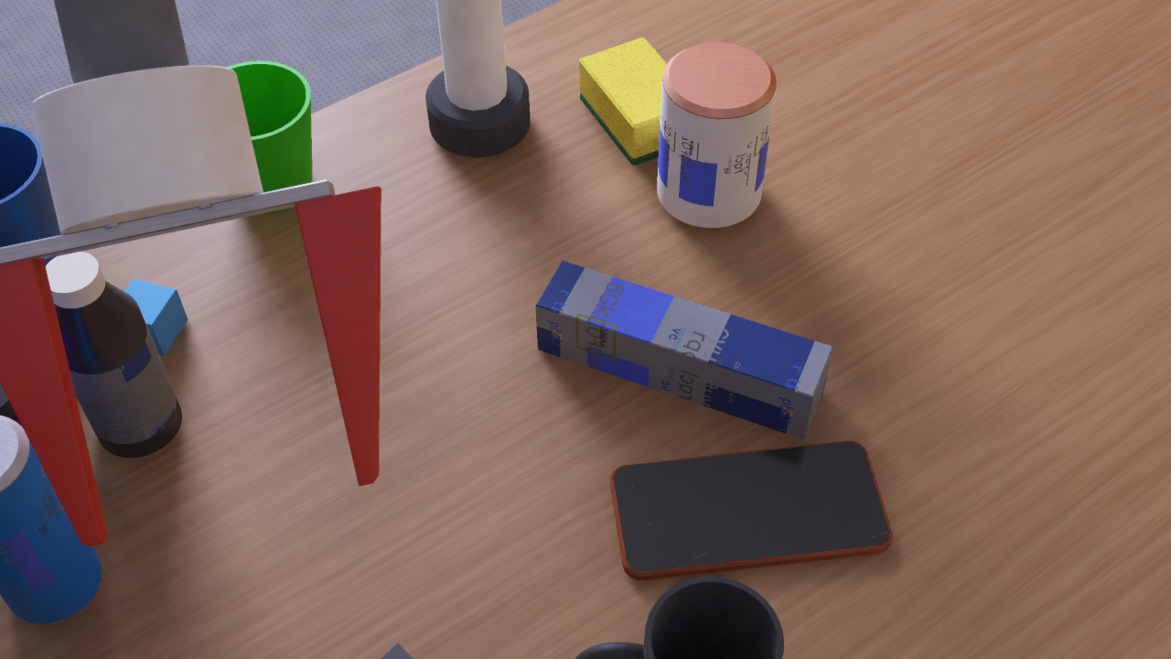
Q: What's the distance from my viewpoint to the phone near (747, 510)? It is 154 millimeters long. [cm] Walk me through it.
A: Actual size = 15.4 cm (as stated)
Edges: (616, 524), (880, 494)
Size in pixels = sqrt((880 - 616)^2 + (524 - 494)^2) = 266 px
Focal length ≈ 1340 px
Depth = focal length * actual size / size in pixels = 1340 * 15.4 / 266 = 77.6 cm
